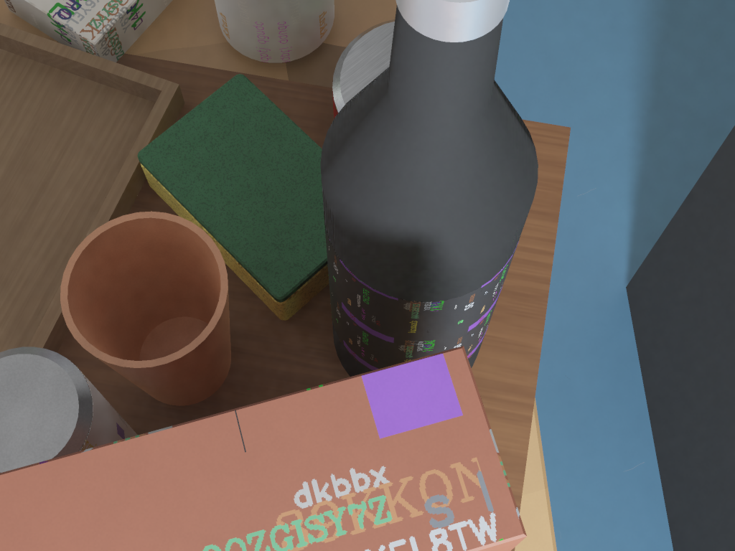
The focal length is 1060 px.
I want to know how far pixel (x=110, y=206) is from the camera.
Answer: 21.4 inches
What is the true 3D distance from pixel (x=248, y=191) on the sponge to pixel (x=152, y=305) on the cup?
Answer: 2.9 inches
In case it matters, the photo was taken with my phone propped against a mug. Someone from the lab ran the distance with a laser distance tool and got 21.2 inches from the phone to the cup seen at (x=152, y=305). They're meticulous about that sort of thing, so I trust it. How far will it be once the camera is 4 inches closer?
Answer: 17.2 inches
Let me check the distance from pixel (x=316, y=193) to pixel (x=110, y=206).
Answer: 4.4 inches
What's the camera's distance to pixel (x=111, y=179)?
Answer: 23.2 inches
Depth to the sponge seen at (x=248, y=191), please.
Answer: 21.7 inches
